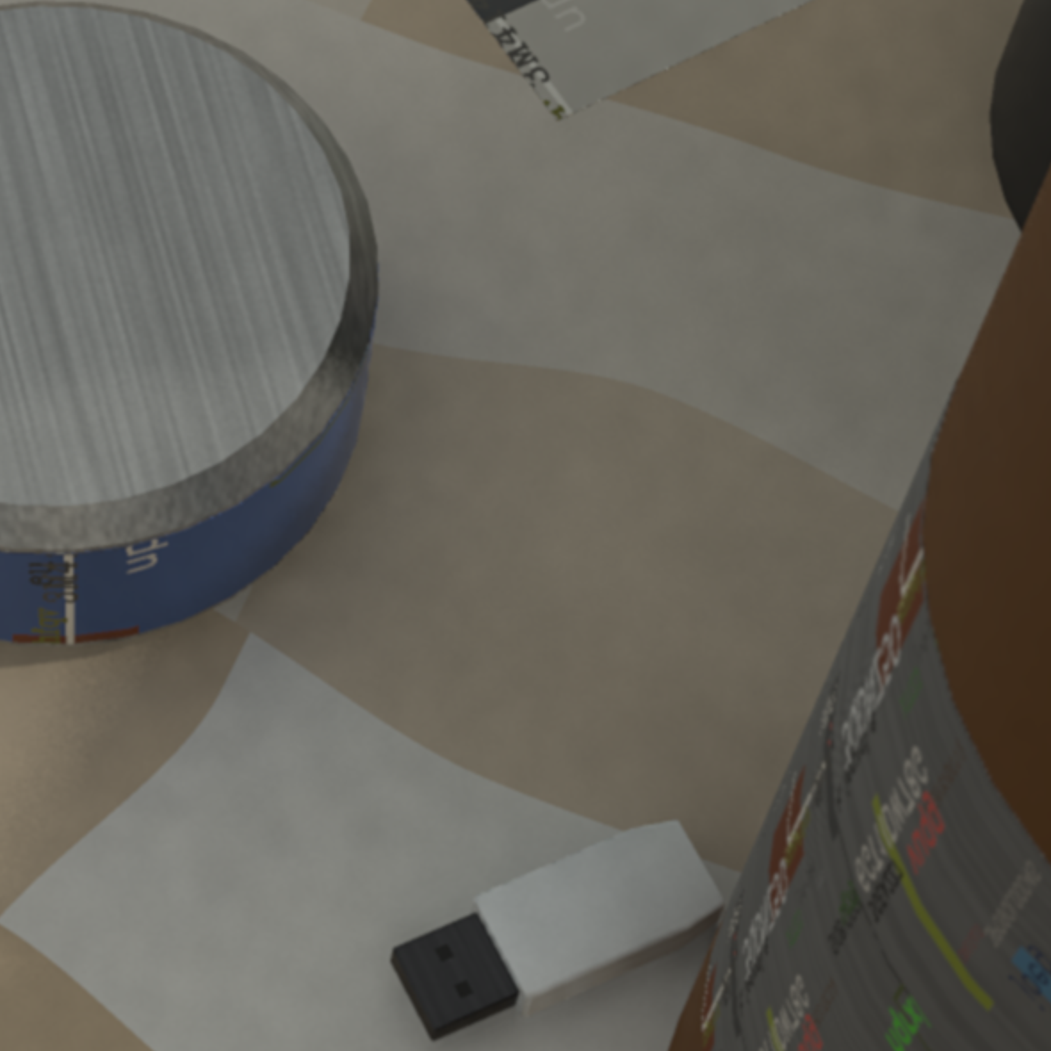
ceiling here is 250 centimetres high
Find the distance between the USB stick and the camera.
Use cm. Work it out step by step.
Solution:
True span ≈ 1.6 cm
Edges: (531, 873), (583, 992)
Span in pixels = √((583 - 531)² + (992 - 873)²) = 130 px
Focal length ≈ 3320 px
Distance from the camera = focal length × true span / span in pixels = 3320 × 1.6 / 130 = 40.9 cm
